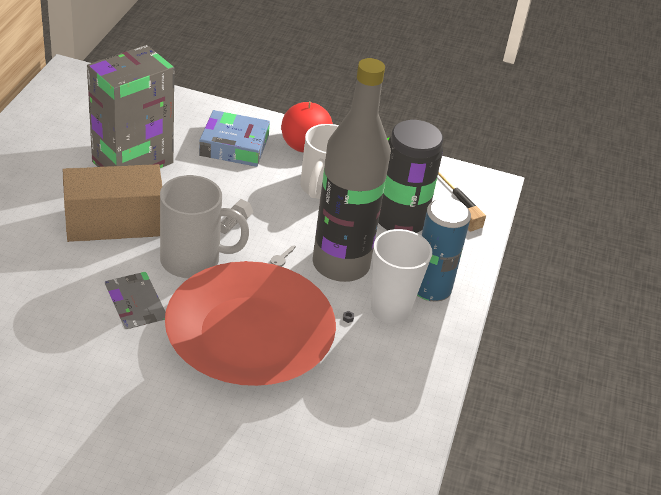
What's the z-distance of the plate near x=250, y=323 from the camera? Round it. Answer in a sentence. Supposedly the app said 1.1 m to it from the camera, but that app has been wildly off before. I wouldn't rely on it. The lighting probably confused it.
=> The depth is 1.3 m.
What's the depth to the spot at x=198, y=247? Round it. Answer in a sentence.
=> It's roughly 1.3 m from the lens.
